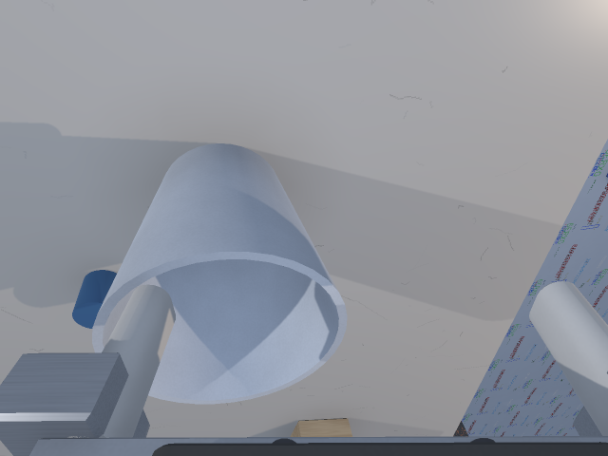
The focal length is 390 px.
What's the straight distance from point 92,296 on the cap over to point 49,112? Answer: 9.3cm
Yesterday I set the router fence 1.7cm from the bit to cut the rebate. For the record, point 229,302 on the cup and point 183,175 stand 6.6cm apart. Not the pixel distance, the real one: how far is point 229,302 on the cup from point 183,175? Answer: 6.6cm
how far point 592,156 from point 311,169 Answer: 16.7cm
